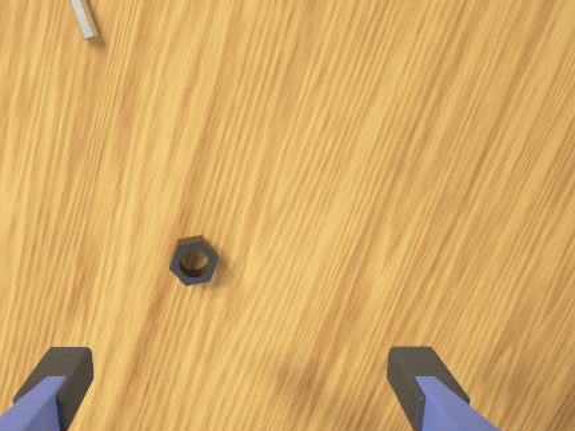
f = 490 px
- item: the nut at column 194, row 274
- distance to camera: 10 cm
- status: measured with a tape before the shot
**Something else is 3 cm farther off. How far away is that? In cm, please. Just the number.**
13

